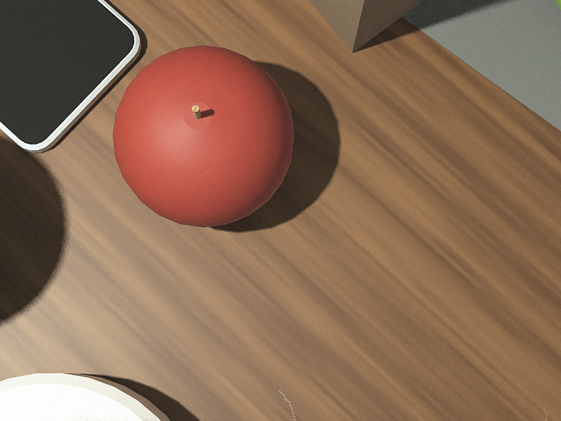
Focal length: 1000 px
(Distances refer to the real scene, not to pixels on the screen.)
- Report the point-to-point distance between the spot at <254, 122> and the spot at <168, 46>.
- 0.087 m
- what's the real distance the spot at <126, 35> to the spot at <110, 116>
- 0.035 m
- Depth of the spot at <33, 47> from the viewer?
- 0.429 m
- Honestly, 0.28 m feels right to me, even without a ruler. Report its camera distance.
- 0.429 m
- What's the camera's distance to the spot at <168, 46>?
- 0.438 m
